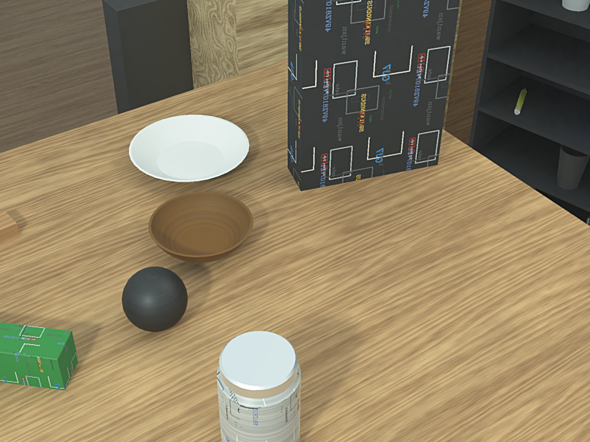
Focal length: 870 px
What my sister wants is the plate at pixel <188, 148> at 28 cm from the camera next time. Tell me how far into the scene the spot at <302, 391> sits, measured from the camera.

84.1 cm

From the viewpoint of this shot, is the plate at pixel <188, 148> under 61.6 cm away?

no

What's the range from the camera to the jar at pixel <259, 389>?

70.4 cm

